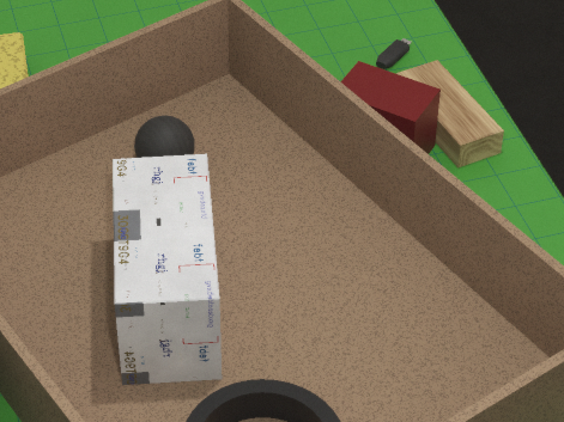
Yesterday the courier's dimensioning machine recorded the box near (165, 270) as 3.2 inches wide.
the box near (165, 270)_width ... 3.2 inches
